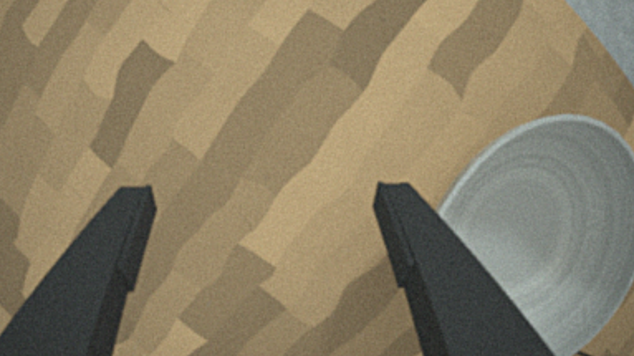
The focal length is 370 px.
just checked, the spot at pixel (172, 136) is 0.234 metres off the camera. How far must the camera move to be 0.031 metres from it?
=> Going by the figure you gave, it's 0.203 metres.
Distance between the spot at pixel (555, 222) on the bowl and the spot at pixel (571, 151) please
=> I get 0.058 metres.
